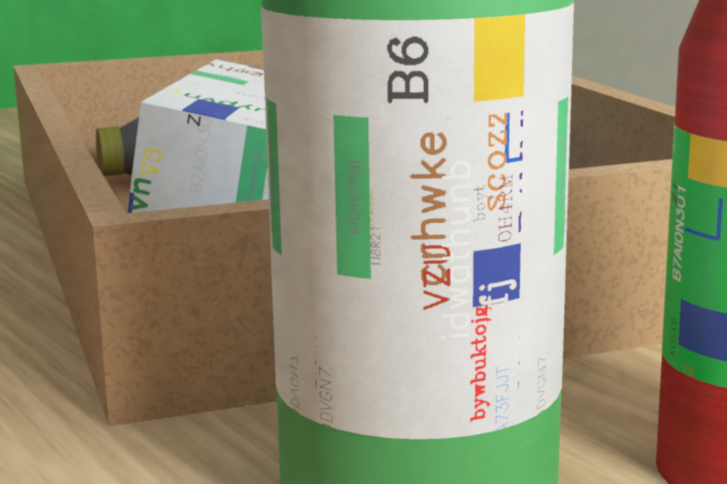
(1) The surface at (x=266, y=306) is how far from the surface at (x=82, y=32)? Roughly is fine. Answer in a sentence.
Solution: They're about 70 centimeters apart.
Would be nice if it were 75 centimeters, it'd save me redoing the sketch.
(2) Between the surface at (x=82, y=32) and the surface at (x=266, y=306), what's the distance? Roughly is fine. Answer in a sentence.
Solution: My estimate is 70 centimeters.
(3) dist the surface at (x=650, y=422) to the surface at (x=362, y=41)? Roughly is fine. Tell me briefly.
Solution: About 20 centimeters.
